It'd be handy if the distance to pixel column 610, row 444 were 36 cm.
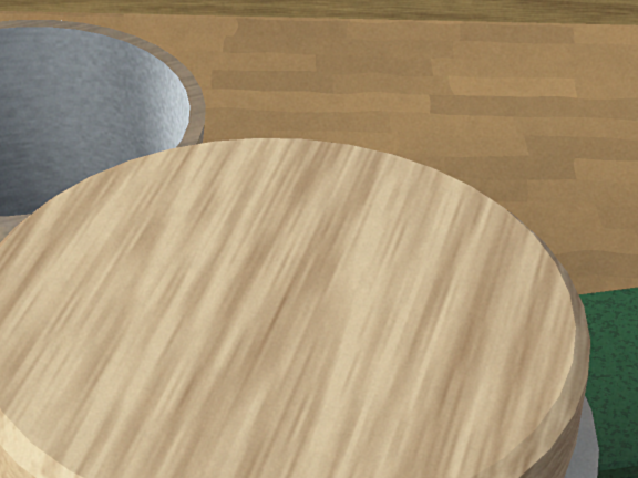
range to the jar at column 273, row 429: 17.7 cm.
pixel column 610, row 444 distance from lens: 34.2 cm.
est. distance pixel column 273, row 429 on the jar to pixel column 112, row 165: 16.6 cm.
